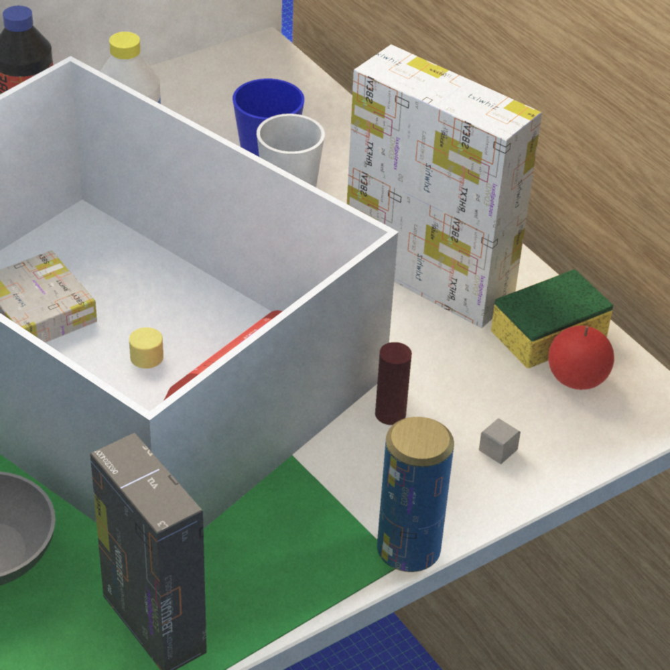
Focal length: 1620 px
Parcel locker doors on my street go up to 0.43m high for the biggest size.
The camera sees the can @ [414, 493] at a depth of 1.25m.
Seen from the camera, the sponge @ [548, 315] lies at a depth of 1.51m.
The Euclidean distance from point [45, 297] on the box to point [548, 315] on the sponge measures 0.47m.
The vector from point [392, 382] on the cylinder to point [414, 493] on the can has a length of 0.18m.
